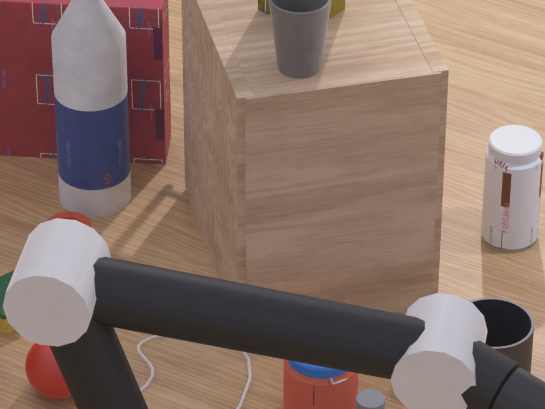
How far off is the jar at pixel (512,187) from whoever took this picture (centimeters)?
Depth: 332 centimetres.
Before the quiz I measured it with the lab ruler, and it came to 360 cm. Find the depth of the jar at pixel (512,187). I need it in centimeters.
From what you told me, 360 centimetres.
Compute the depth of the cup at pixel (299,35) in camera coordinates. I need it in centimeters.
It's 331 centimetres away.
